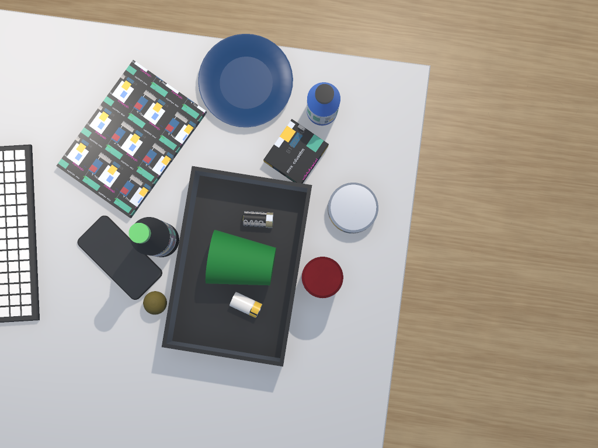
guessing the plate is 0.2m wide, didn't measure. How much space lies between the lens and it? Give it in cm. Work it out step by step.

Physical size ≈ 16.1 cm
Endpoints: (212, 113), (278, 47)
Size in pixels = √((278 − 212)² + (113 − 47)²) = 93 px
Focal length ≈ 930 px
Depth = focal length × physical size ÷ size in pixels = 930 × 16.1 ÷ 93 = 161.0 cm
